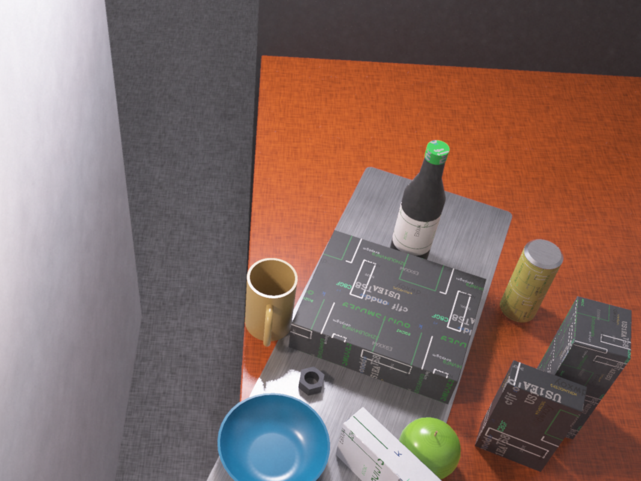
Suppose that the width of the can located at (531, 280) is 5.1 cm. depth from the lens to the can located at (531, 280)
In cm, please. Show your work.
True size ≈ 5.1 cm (given)
Opposite edges: (513, 272), (547, 289)
Apparent size = √((547 - 513)² + (289 - 272)²) = 38 px
Focal length ≈ 820 px
Depth = focal length · true size / apparent size = 820 · 5.1 / 38 = 110.1 cm
